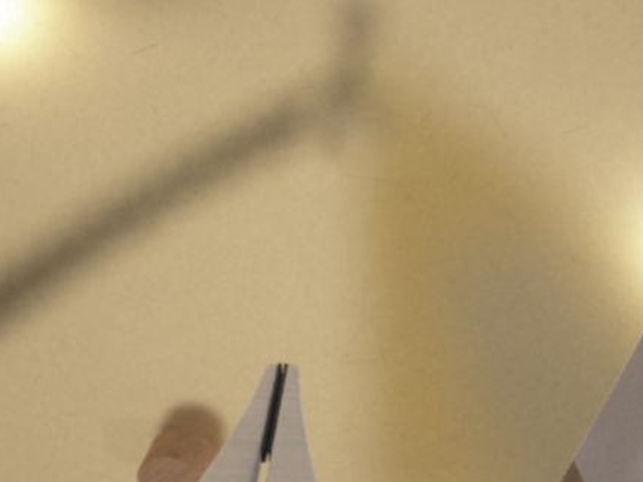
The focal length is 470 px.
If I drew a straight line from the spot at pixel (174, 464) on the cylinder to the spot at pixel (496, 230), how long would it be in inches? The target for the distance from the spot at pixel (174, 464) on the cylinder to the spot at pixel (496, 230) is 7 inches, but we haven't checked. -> 8.6
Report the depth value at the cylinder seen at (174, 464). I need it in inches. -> 10.5
